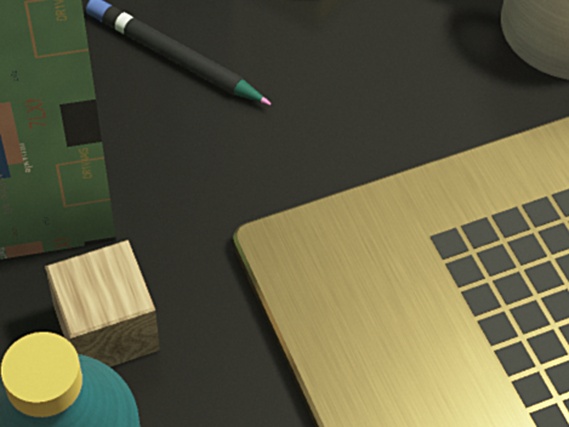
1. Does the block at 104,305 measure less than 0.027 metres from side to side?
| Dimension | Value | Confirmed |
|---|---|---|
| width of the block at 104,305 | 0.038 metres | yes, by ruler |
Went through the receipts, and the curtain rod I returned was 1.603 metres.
No
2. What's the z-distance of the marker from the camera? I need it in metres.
Roughly 0.69 metres
